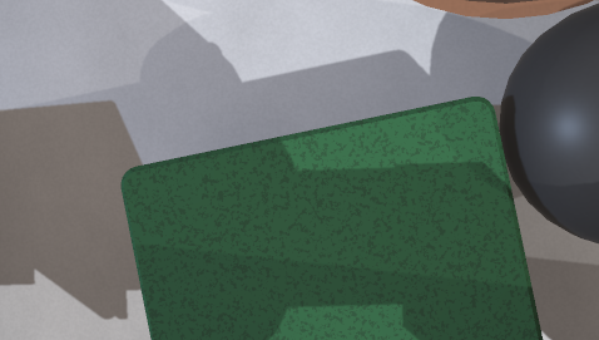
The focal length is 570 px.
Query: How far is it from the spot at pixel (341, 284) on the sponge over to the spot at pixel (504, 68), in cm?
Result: Approx. 6.7cm
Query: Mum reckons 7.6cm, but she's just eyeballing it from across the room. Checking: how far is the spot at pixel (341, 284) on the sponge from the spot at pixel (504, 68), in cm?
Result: Approx. 6.7cm
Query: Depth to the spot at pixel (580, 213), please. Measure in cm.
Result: Approx. 9.7cm
